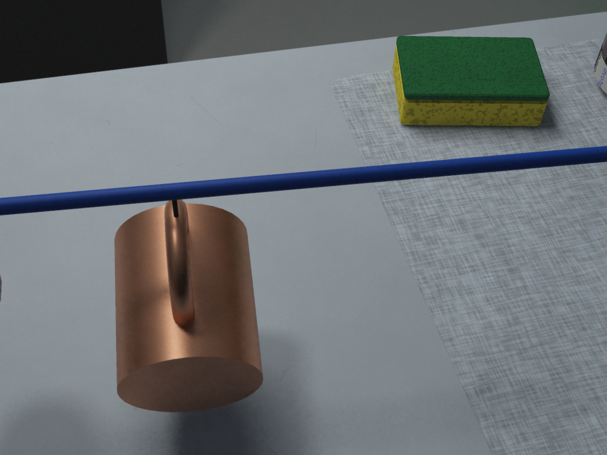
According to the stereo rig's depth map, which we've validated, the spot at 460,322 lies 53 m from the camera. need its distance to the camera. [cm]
That 53 m doesn't fit this picture. I'd estimate 53.2 centimeters.

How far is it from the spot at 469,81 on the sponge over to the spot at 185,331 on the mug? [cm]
33.1 centimeters

